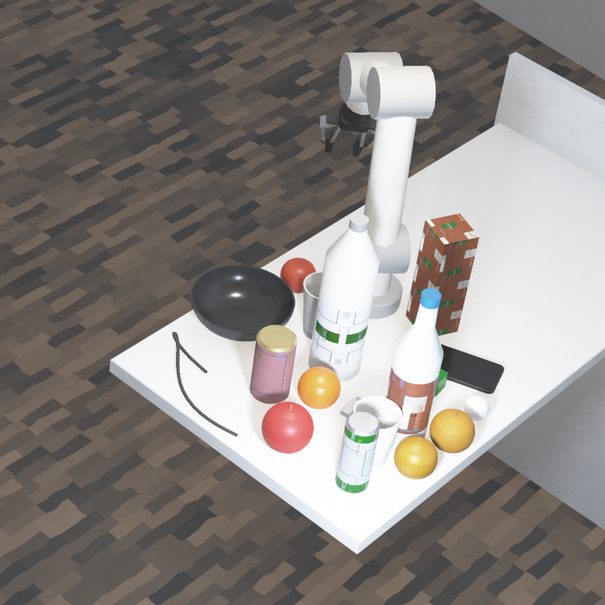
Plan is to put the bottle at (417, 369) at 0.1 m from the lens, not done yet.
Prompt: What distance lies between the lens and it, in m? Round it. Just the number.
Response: 2.8

